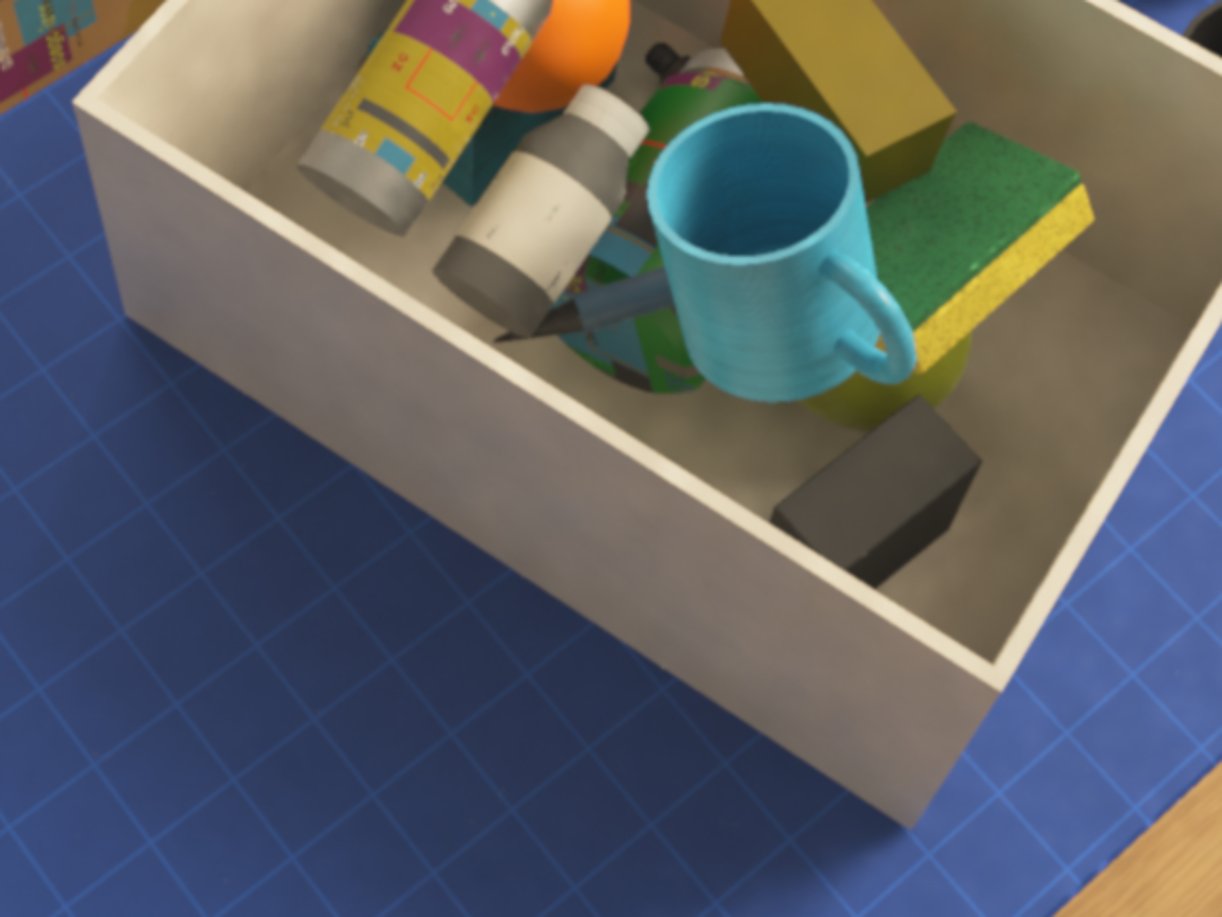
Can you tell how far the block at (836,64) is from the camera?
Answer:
Around 90.4 cm.
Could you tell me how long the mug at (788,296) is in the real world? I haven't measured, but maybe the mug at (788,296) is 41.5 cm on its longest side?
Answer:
Around 10.5 cm, longest side.
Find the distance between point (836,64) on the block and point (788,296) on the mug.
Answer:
About 11.6 cm.
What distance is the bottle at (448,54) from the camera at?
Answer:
It's 87.4 cm away.
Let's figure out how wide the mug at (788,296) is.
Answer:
I'd say 6.9 cm.
